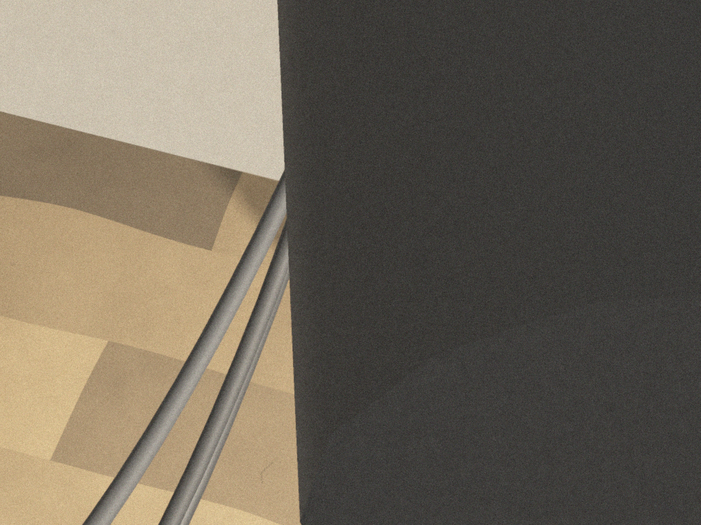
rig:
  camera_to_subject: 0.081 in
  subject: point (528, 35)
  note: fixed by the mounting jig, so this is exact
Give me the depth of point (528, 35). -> It looks closer to 10.7 in, so I'd double-check that 0.081 in.
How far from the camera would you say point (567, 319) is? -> Roughly 9.7 in
